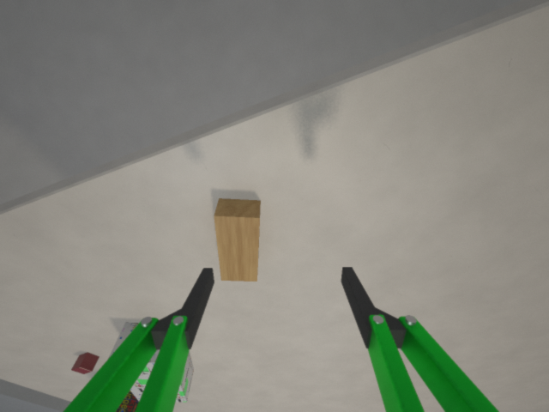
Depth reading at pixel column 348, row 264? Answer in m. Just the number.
0.297
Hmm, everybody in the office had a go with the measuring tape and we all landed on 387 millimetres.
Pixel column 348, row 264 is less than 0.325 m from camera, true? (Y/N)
N
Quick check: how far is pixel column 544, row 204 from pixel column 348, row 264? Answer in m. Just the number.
0.258
